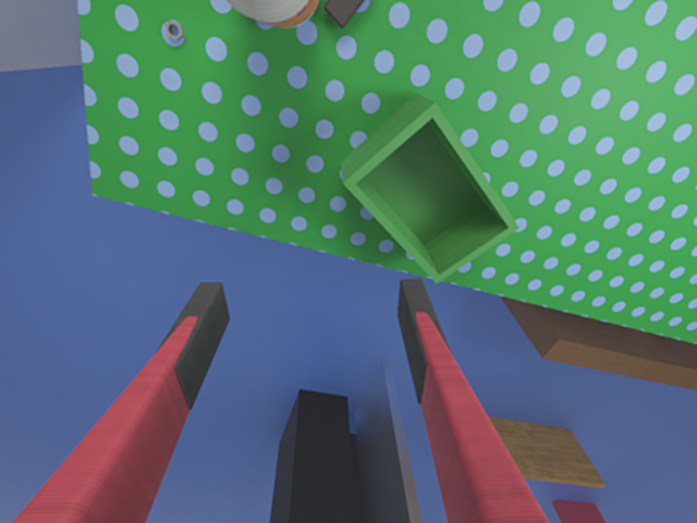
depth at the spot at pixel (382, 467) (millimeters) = 1335
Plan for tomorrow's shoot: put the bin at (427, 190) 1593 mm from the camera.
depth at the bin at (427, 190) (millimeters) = 386
